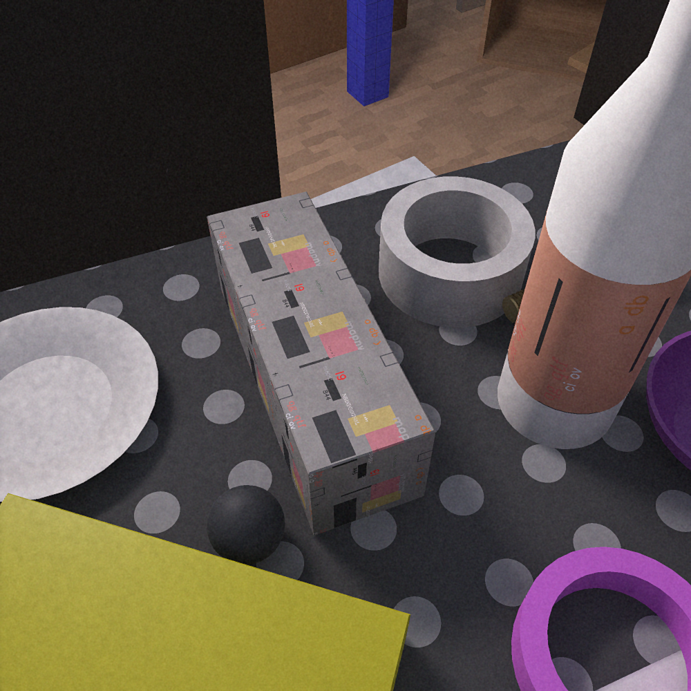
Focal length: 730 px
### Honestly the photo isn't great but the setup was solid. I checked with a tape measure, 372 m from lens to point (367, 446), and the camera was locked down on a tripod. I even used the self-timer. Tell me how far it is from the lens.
Roughly 372 mm. The 372 m figure must have the wrong number or unit.

